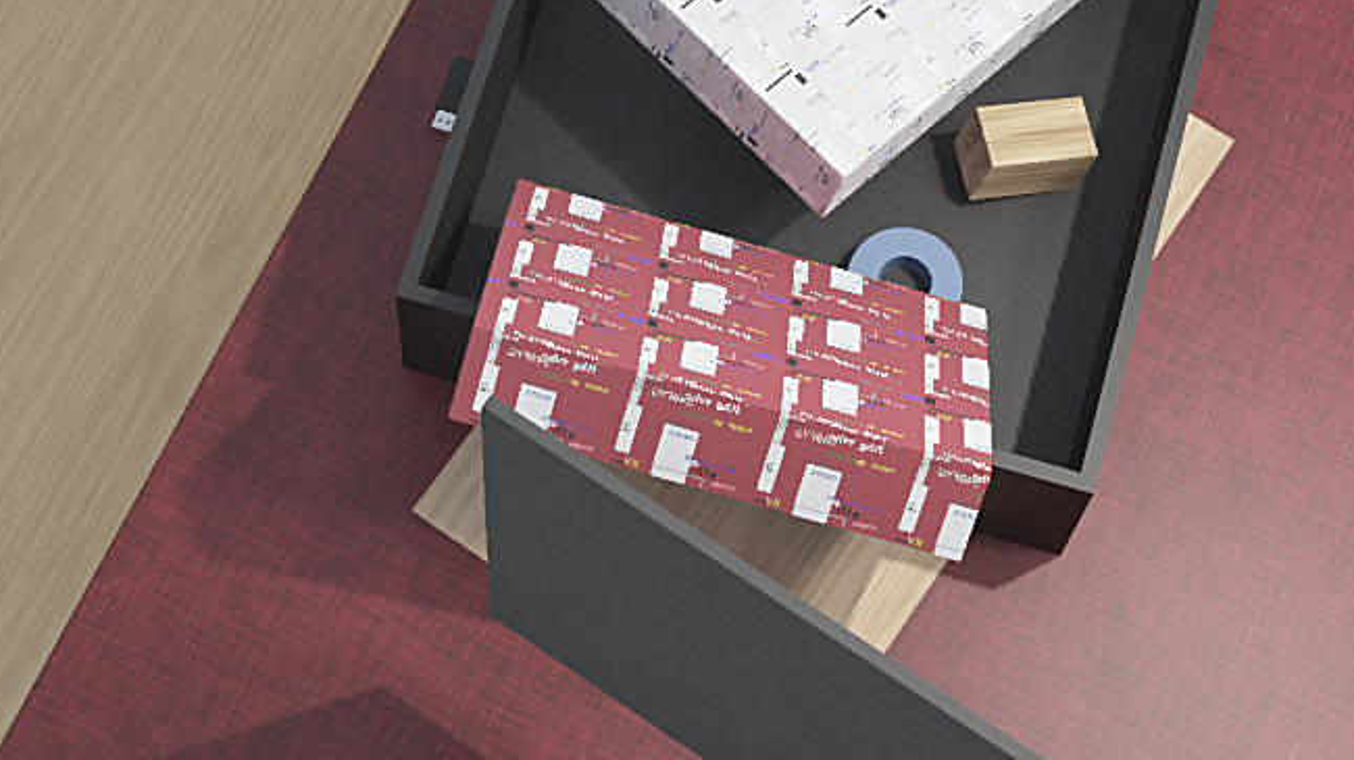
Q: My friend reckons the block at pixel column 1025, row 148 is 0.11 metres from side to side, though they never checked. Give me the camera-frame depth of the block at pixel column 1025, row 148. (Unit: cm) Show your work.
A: Physical size ≈ 5.5 cm
Opposite edges: (1020, 102), (1030, 191)
Apparent size = √((1030 − 1020)² + (191 − 102)²) = 90 px
Focal length ≈ 3260 px
Depth = focal length × physical size ÷ apparent size = 3260 × 5.5 ÷ 90 = 199.2 cm
